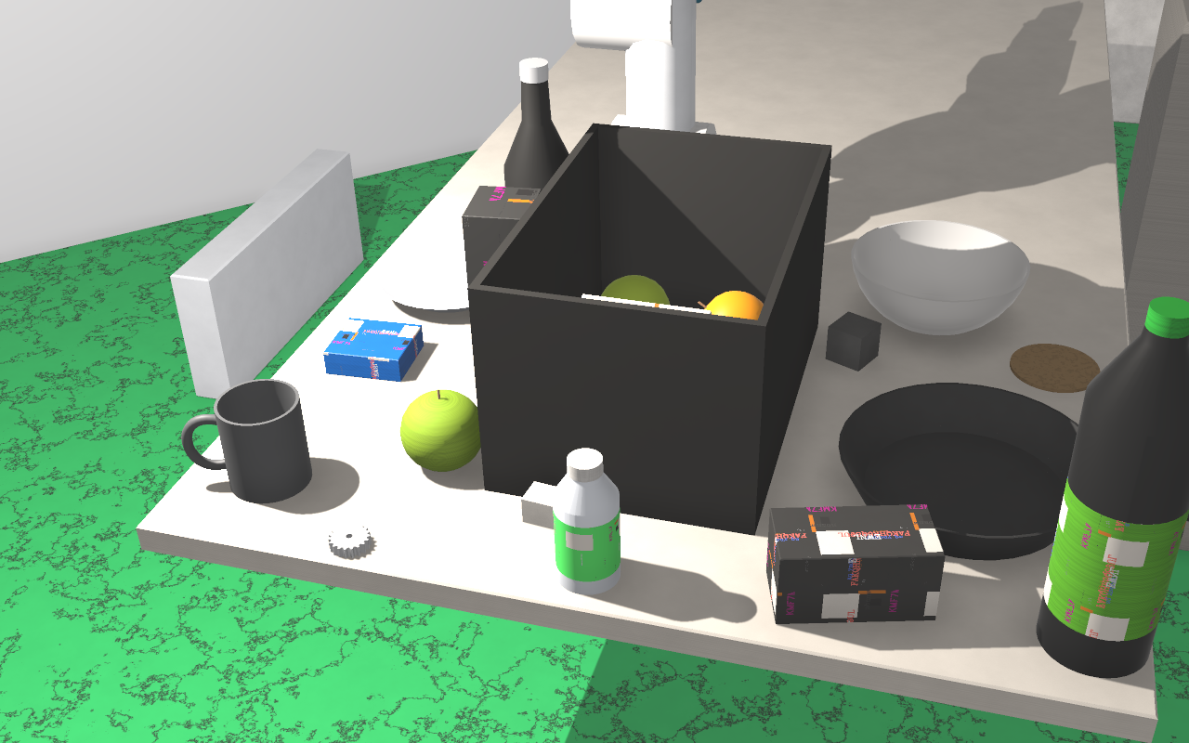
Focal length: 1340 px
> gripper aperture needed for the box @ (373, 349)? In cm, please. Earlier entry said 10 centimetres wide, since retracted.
9.6 centimetres
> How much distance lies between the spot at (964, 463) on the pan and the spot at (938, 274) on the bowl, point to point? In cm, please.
35.4 centimetres
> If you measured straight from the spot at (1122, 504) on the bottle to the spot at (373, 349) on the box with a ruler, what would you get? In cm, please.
78.8 centimetres
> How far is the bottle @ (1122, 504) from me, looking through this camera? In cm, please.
96.6 centimetres
